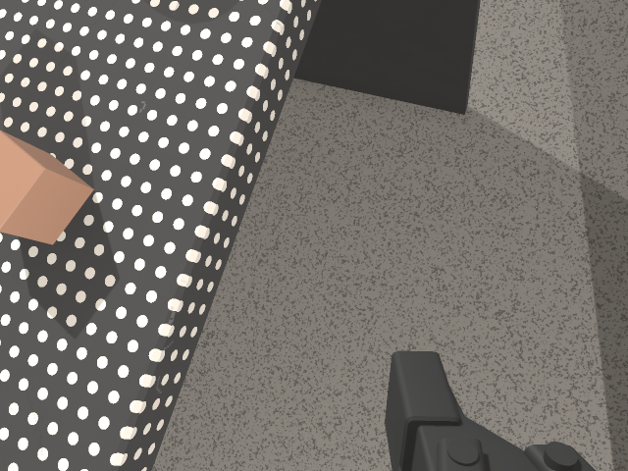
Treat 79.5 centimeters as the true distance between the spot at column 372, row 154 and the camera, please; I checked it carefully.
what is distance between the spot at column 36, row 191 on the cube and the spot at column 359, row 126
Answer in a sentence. I get 70.9 centimeters.
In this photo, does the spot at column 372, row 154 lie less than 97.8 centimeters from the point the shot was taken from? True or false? true
